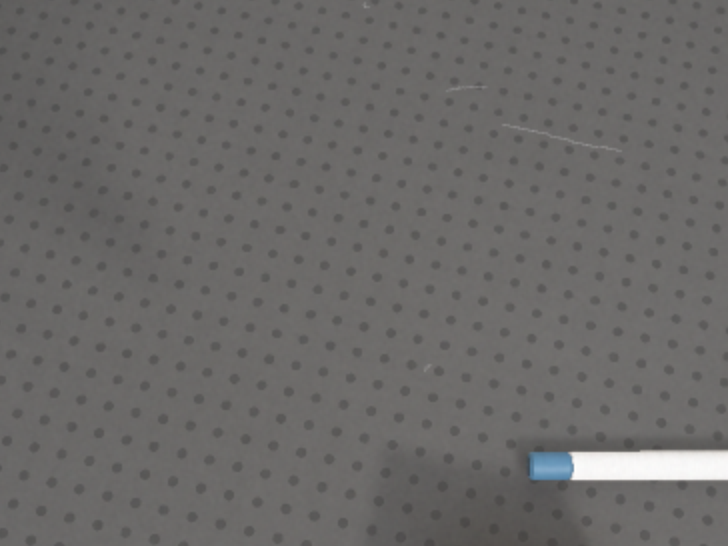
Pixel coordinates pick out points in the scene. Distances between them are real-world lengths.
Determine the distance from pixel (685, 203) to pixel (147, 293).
8 inches
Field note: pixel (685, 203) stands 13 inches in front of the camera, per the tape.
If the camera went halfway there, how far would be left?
6.5 inches
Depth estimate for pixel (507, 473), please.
11.4 inches
